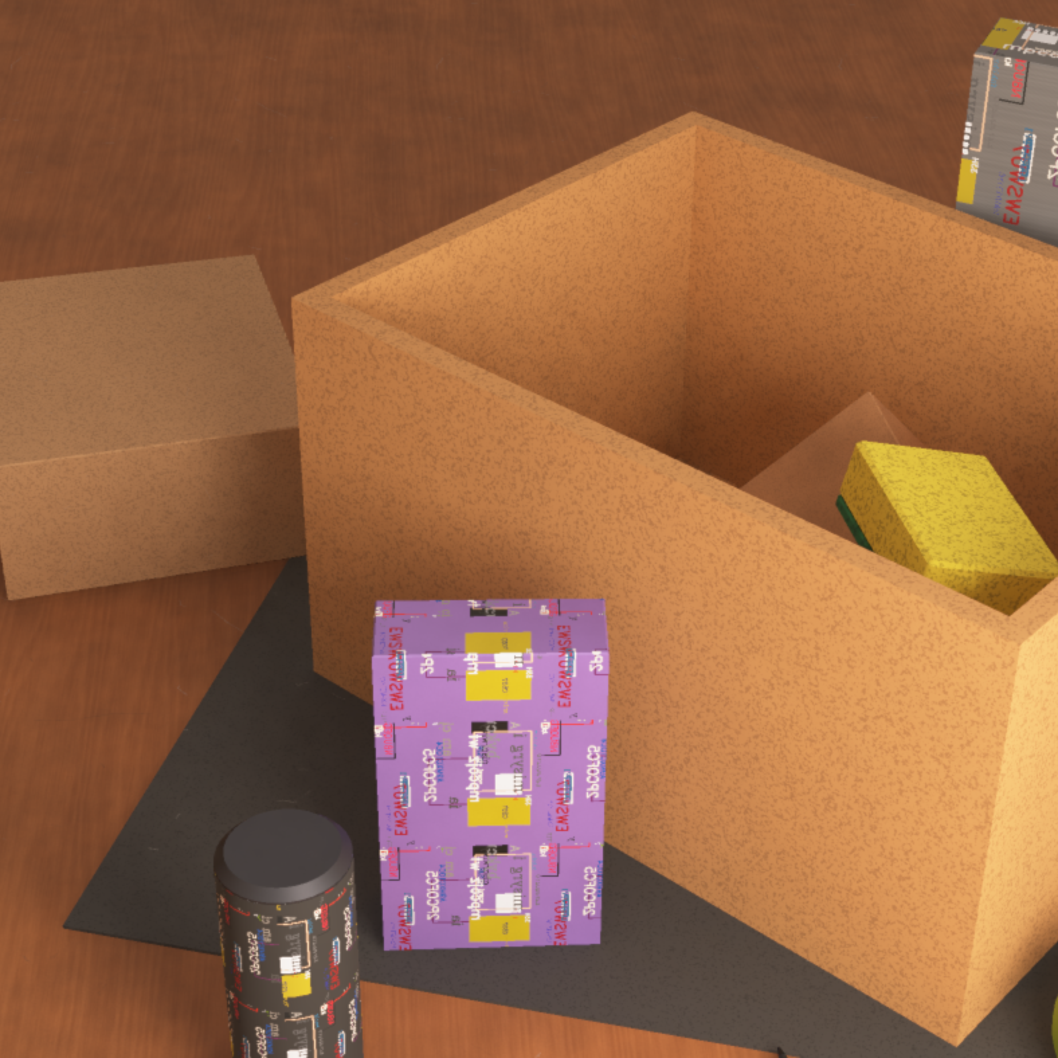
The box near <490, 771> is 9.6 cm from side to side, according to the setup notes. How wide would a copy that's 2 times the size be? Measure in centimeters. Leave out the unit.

19.2

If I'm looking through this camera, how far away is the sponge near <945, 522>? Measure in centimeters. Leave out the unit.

99

